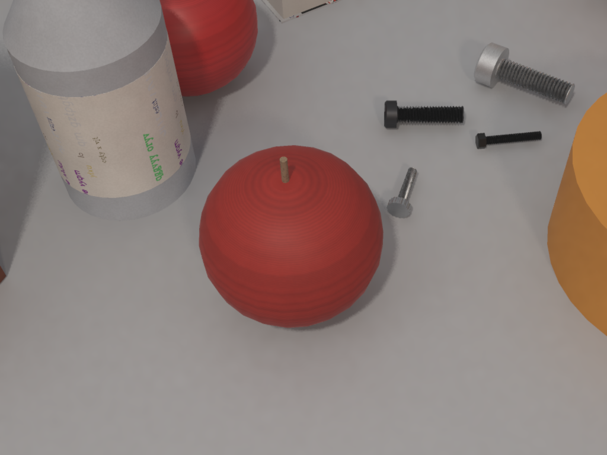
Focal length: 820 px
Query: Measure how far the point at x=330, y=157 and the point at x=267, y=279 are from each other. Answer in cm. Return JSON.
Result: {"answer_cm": 5}
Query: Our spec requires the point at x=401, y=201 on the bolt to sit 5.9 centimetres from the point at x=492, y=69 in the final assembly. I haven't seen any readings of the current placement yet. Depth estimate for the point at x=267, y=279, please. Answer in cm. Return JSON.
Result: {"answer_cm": 26.7}
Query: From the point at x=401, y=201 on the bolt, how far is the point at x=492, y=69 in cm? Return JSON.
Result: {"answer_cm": 8.6}
